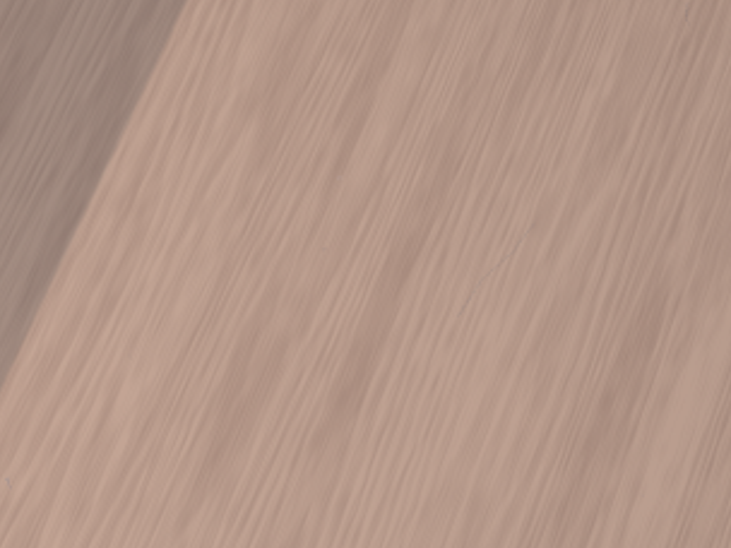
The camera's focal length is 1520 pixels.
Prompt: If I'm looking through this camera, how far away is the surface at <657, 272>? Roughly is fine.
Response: 43 cm, roughly.

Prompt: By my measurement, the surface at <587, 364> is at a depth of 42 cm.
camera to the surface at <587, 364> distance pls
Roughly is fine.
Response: The depth is 42 cm.

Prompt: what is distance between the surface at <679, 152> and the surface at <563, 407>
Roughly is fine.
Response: I get 8 cm.

